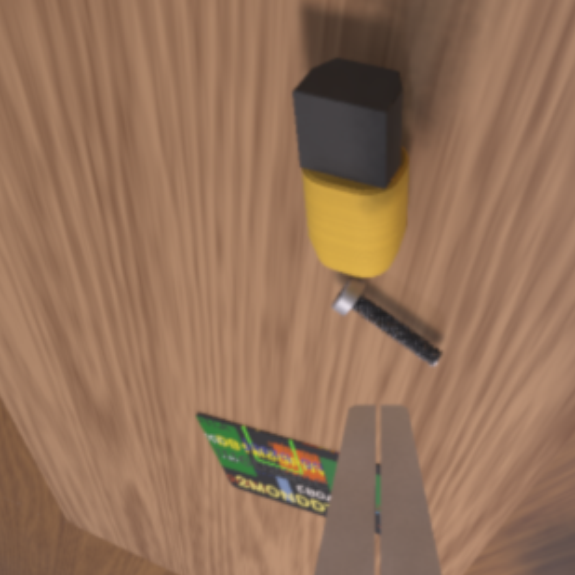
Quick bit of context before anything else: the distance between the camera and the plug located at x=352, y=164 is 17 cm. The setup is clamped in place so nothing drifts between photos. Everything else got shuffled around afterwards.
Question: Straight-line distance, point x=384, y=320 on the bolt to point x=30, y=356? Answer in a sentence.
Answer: In the real scene, point x=384, y=320 on the bolt and point x=30, y=356 are separated by 23.1 cm, point to point.

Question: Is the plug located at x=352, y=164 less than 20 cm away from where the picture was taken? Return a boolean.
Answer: True

